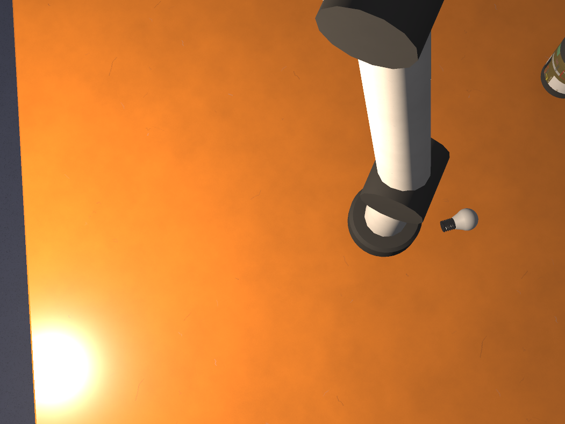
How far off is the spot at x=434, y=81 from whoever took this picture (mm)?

1031 mm

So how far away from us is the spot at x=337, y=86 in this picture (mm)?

1030 mm

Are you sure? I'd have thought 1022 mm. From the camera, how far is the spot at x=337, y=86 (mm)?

1030 mm

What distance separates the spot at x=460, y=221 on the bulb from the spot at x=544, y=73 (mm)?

211 mm

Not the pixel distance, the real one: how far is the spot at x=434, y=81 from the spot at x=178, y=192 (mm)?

334 mm

